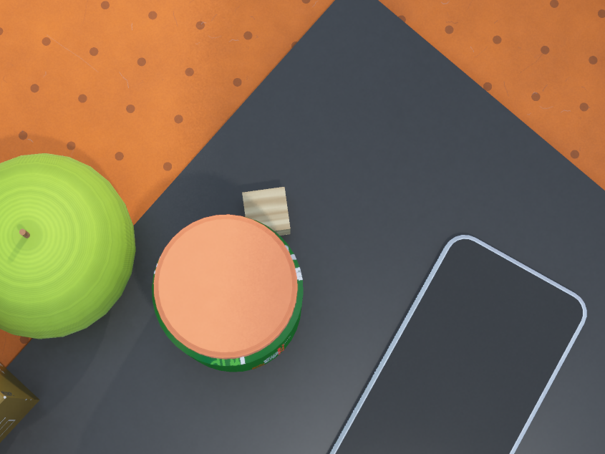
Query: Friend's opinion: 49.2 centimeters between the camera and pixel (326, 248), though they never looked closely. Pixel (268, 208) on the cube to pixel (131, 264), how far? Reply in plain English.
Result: About 6.7 centimeters apart.
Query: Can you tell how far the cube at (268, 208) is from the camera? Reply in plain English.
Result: Estimated at 63.8 centimeters.
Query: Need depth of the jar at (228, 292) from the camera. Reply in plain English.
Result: About 55.2 centimeters from the camera.
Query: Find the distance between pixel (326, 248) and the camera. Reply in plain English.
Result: About 65.5 centimeters.
